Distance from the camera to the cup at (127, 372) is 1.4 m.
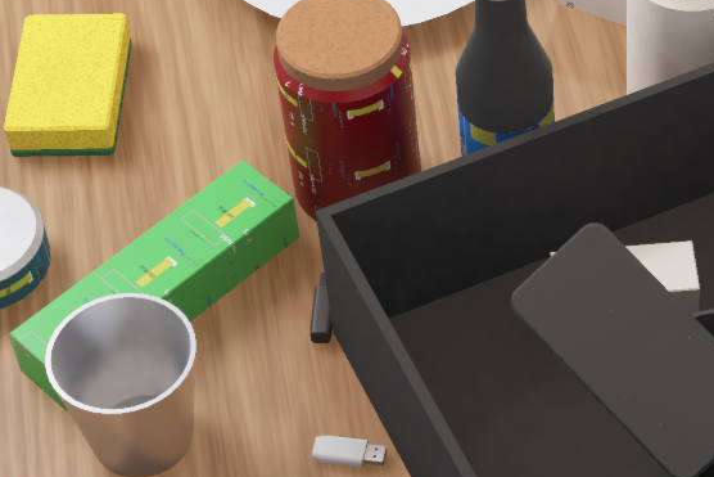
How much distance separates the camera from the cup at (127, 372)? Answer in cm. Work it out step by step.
Distance from the camera ≈ 140.0 cm (your figure)
No estimate is needed, so the answer is 140.0 cm.
